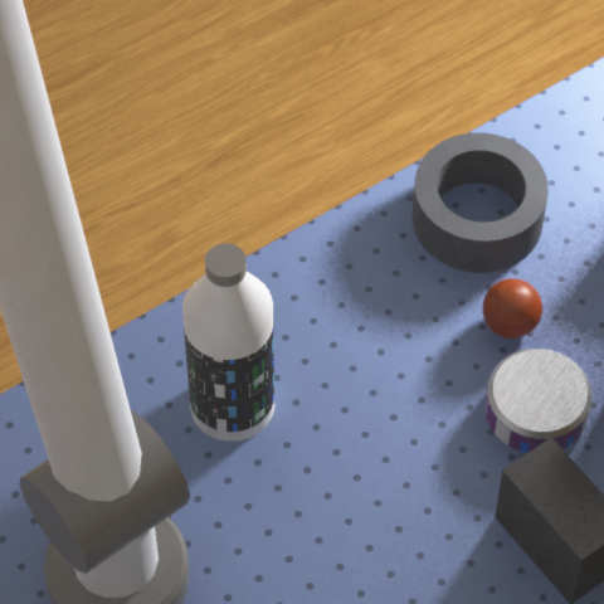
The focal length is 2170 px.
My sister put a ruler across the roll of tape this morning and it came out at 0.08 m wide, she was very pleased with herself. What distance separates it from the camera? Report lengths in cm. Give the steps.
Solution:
Physical size ≈ 8.0 cm (from the question)
Edge pixels: (414, 191), (544, 213)
Size in pixels = sqrt((544 - 414)^2 + (213 - 191)^2) = 132 px
Depth = focal length * physical size / size in pixels = 2170 * 8.0 / 132 = 131.5 cm
